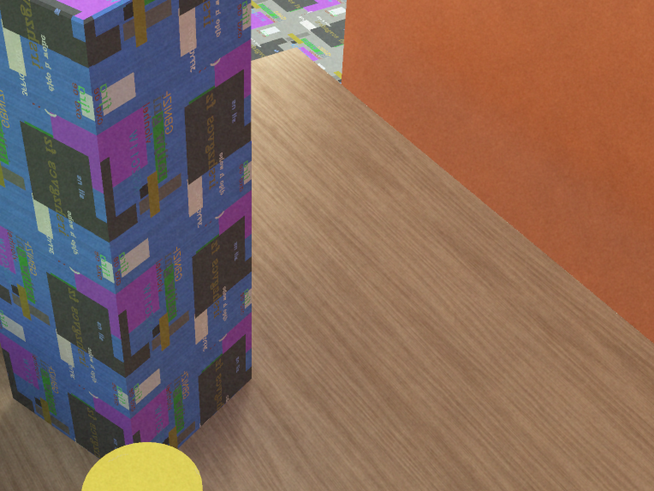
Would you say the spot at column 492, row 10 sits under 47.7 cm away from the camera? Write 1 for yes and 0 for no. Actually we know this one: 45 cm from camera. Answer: 1
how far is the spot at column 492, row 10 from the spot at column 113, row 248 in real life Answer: 25 cm
